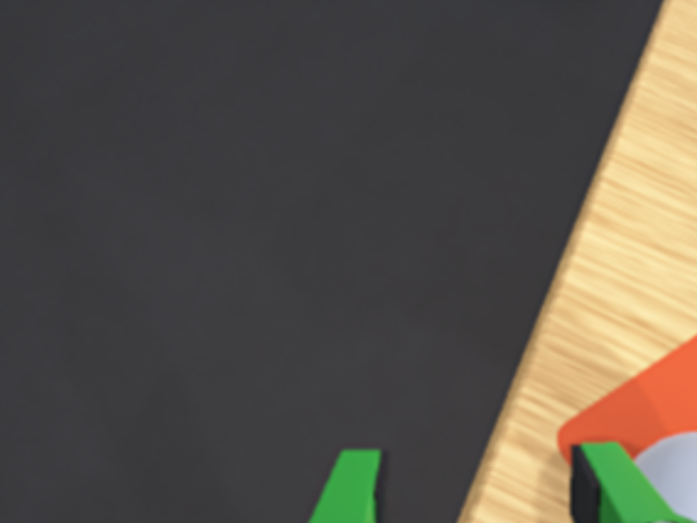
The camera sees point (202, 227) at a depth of 130 centimetres.
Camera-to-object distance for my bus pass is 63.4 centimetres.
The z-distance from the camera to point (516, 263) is 130 centimetres.
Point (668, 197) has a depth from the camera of 34.2 centimetres.
